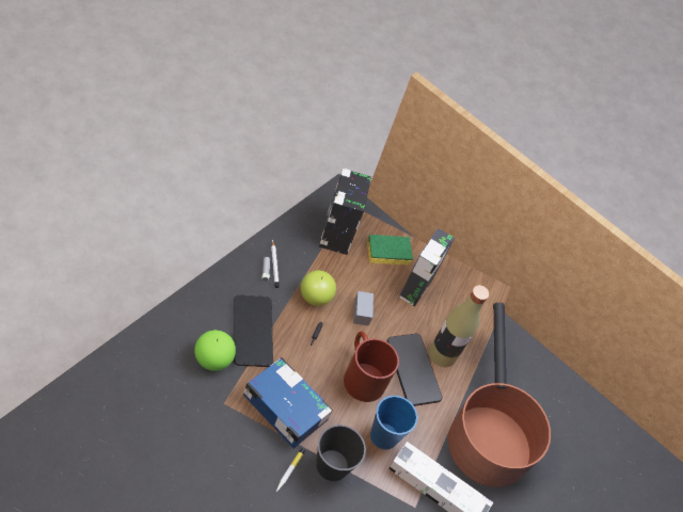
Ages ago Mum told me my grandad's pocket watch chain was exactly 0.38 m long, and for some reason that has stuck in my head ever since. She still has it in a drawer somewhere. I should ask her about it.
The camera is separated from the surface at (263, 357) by 1.79 m.
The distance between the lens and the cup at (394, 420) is 1.75 m.
